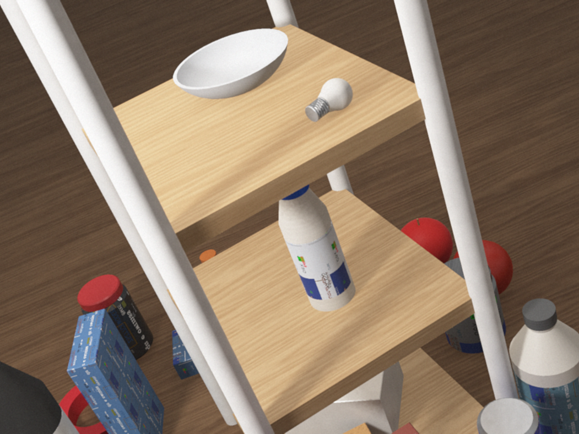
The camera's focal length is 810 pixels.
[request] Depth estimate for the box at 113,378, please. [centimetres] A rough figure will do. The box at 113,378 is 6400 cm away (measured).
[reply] I think there's been a mix-up: it looks like 91 cm, not 6400 cm.
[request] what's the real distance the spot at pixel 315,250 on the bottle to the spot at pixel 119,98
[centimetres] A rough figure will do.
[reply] 135 cm.
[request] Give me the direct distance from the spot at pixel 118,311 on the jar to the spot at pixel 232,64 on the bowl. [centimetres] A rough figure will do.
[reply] 47 cm.
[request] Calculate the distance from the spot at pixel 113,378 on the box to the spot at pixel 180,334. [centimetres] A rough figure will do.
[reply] 9 cm.
